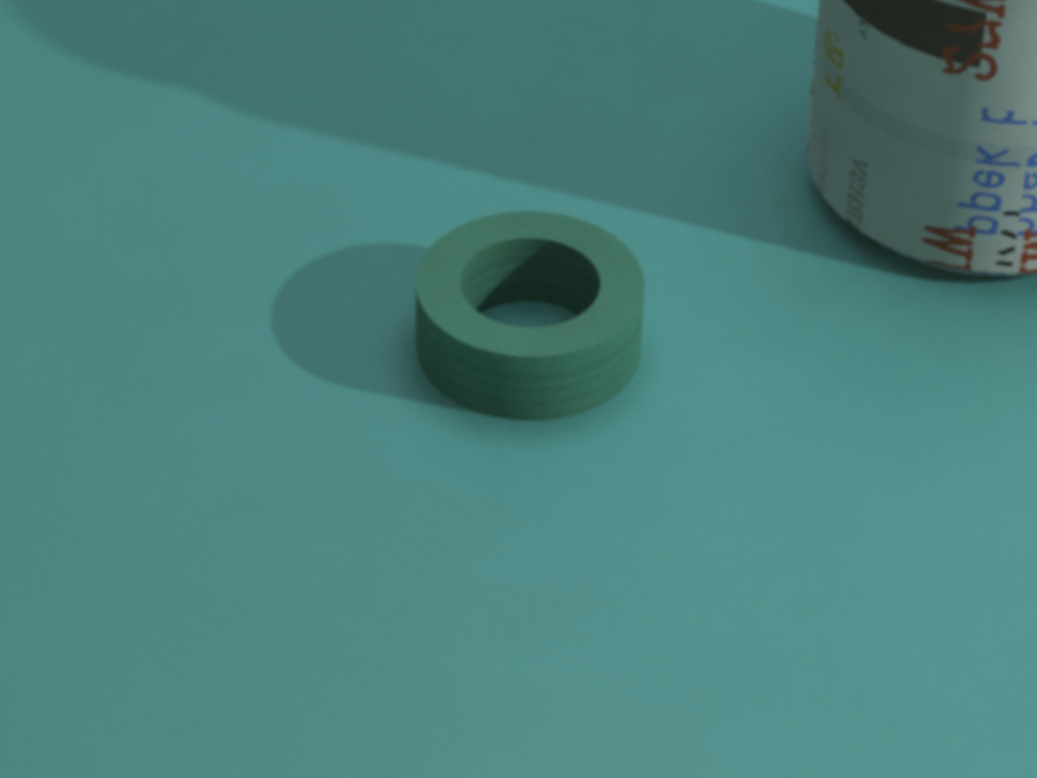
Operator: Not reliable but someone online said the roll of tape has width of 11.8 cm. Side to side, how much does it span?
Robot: Roughly 5 cm.
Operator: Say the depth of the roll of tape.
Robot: Roughly 74.5 cm.
